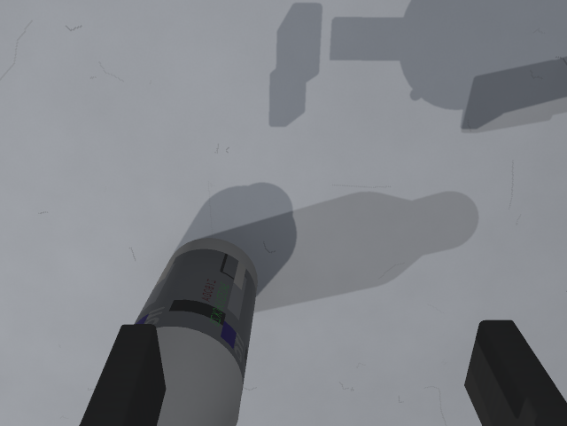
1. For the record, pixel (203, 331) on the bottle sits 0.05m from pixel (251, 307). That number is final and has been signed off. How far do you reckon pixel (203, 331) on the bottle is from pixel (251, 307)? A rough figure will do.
Straight line: 0.05m.
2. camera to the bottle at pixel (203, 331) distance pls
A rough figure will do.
The camera is 0.18m from the bottle at pixel (203, 331).
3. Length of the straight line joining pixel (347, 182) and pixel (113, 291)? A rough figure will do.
0.14m
